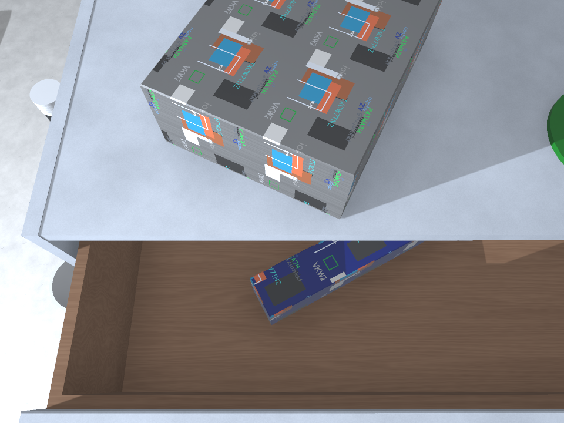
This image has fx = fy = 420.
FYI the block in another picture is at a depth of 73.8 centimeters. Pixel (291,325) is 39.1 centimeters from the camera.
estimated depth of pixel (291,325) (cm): 39.1
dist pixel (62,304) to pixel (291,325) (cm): 26.5
